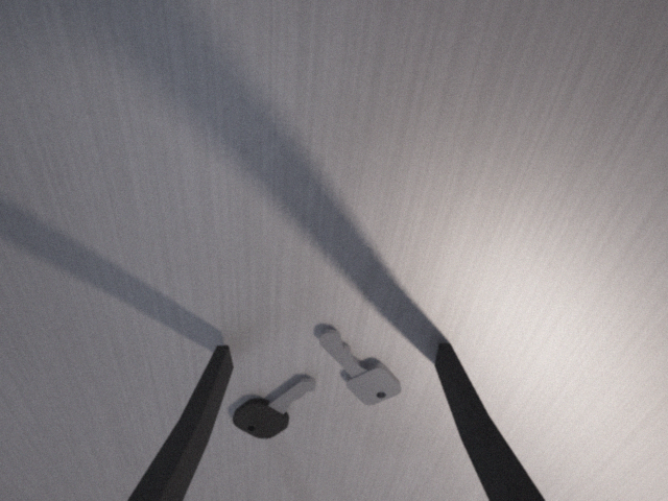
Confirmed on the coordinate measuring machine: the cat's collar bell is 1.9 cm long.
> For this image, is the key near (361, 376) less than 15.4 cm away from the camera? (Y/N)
Y.
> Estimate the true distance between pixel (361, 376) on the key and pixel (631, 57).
In the real scene, pixel (361, 376) on the key and pixel (631, 57) are separated by 12.4 cm, point to point.
